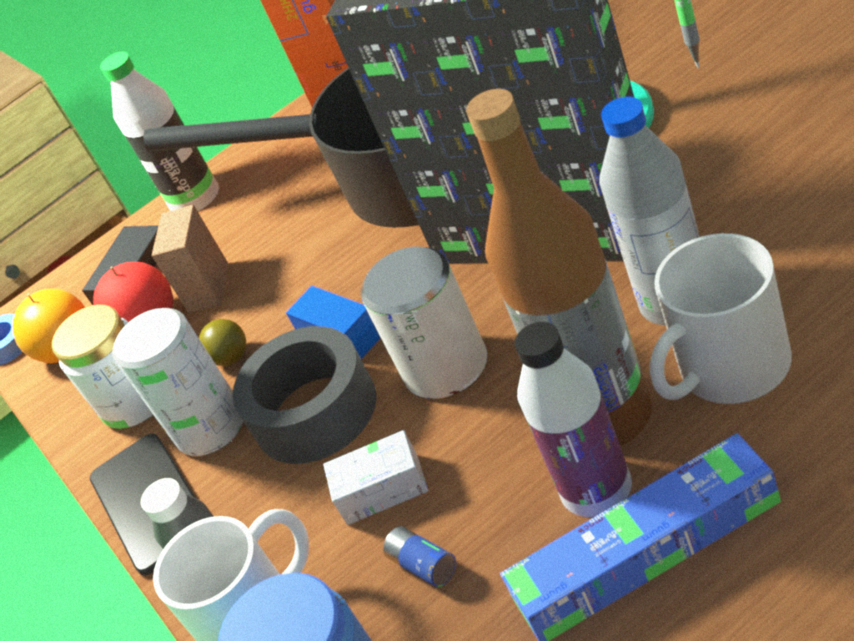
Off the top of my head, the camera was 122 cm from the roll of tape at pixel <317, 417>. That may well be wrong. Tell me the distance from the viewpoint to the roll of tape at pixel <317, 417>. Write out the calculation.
True size: about 10.8 cm
Edges: (249, 431), (361, 359)
Apparent size = sqrt((361 - 249)^2 + (431 - 359)^2) = 133 px
Focal length: about 1320 px
Depth = focal length * true size / apparent size = 1320 * 10.8 / 133 = 107.2 cm
